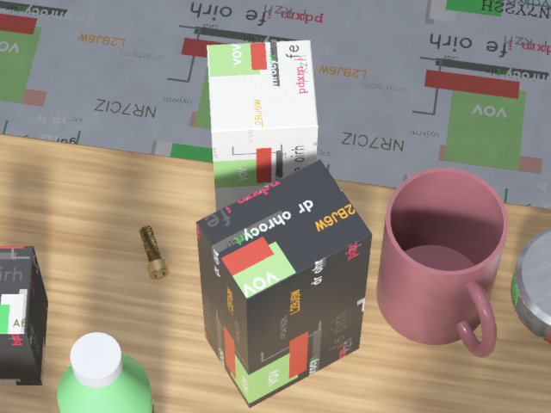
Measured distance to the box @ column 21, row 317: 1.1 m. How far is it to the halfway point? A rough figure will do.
That comes to 0.55 m.

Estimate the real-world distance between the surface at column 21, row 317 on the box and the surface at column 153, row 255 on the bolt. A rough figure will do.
I get 0.14 m.

